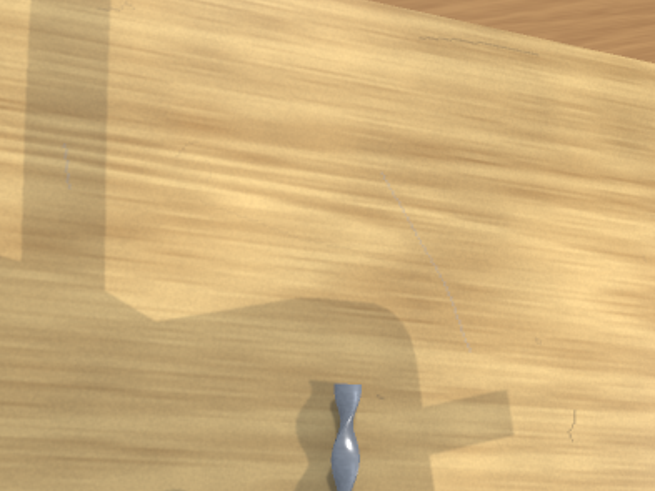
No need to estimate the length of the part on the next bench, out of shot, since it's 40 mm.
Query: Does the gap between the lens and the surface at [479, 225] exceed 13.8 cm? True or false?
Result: True
